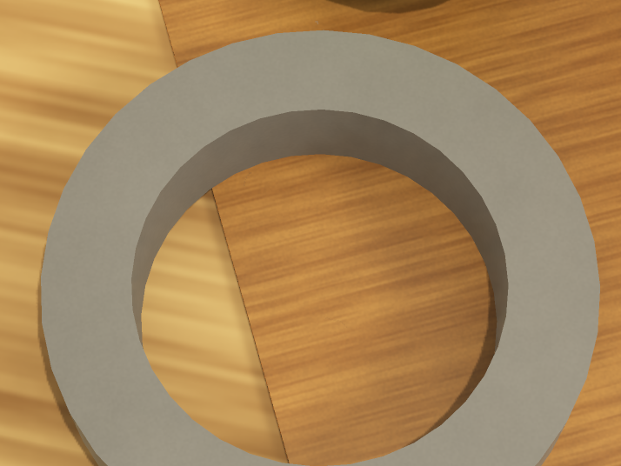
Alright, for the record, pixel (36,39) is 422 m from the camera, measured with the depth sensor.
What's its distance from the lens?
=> Roughly 422 millimetres. The 422 m figure must have the wrong number or unit.
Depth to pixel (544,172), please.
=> Roughly 383 millimetres from the viewpoint.
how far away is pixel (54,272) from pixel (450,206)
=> Roughly 88 millimetres.
